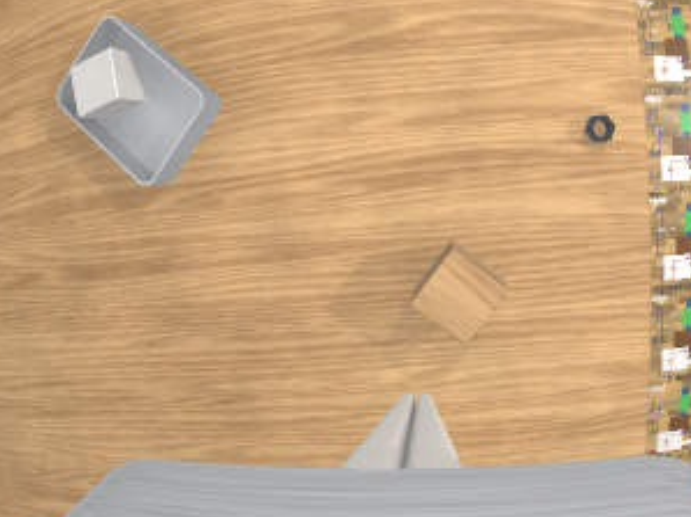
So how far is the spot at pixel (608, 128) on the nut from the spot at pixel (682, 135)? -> 87 centimeters
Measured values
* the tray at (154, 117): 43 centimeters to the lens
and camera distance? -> 43 centimeters
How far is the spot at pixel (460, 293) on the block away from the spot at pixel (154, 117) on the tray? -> 28 centimeters
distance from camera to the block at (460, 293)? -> 36 centimeters
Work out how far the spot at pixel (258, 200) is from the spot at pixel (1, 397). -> 39 centimeters
